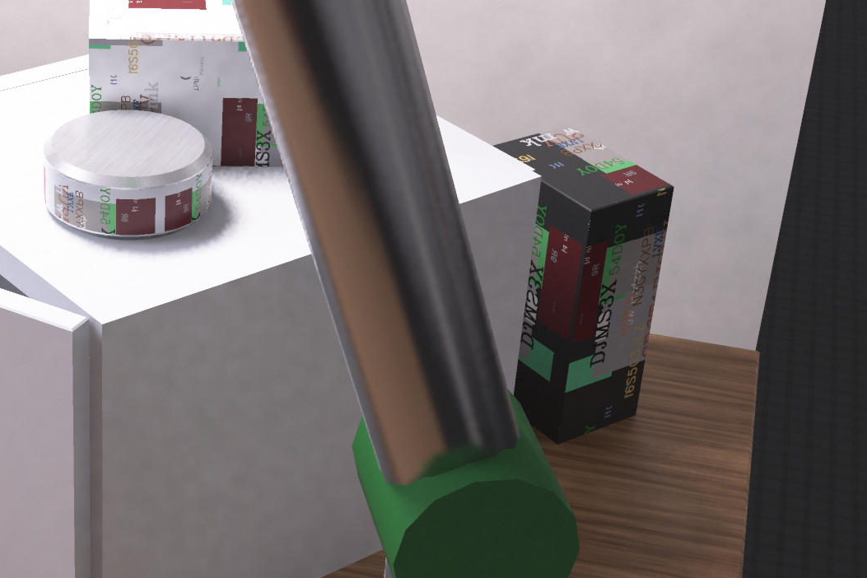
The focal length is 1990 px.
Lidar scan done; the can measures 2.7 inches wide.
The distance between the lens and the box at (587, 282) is 38.2 inches.
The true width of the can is 2.7 inches.
